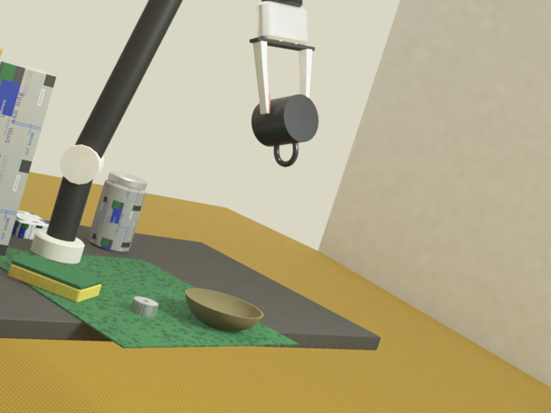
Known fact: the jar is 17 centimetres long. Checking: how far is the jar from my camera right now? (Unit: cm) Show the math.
Real span = 17.0 cm (from the question)
Endpoints: (106, 250), (129, 174)
Apparent span = √((129 − 106)² + (250 − 174)²) = 79 px
Focal length ≈ 920 px
Depth = focal length × real span ÷ apparent span = 920 × 17.0 ÷ 79 = 198.0 cm
